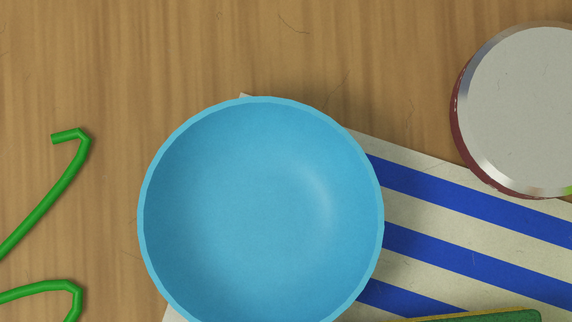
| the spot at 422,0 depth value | 59.2 cm |
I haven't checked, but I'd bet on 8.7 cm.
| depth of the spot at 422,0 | 59.2 cm |
